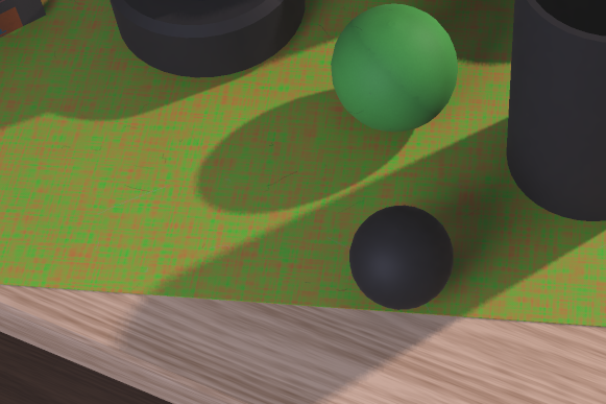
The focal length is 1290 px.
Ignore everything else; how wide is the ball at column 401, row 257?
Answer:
about 4.1 cm
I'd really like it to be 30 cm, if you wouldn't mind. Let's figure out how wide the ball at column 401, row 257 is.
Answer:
about 4.1 cm
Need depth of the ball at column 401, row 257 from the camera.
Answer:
about 50.7 cm
